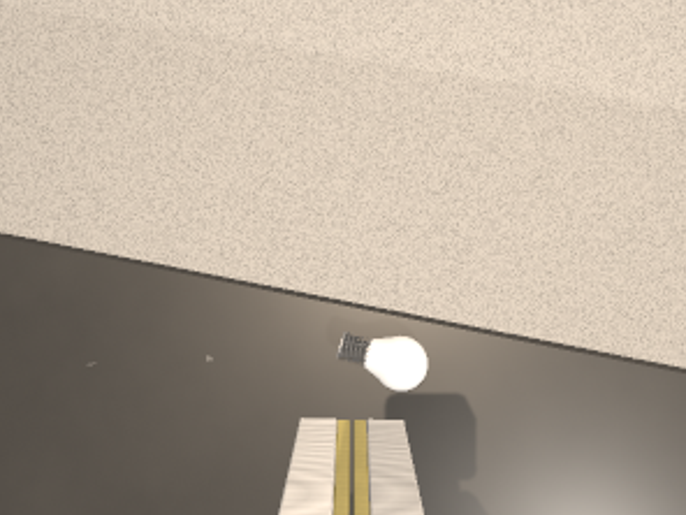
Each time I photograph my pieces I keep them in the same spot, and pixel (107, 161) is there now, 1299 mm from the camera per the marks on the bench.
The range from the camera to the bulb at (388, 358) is 308 mm.
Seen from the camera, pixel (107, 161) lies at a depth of 1299 mm.
